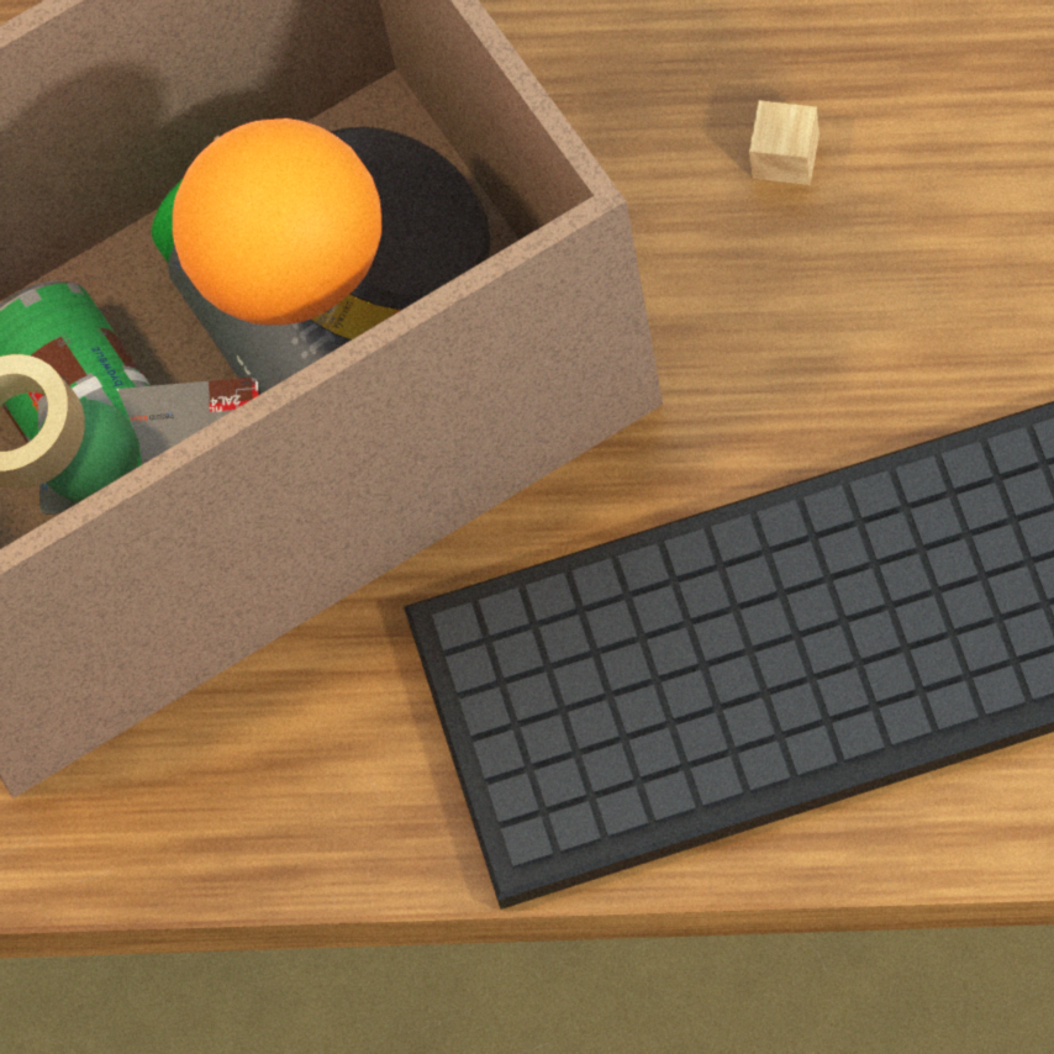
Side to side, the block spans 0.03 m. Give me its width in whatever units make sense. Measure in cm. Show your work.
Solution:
Actual size ≈ 3.0 cm, as given
No estimate is needed, so the answer is 3.0 cm.
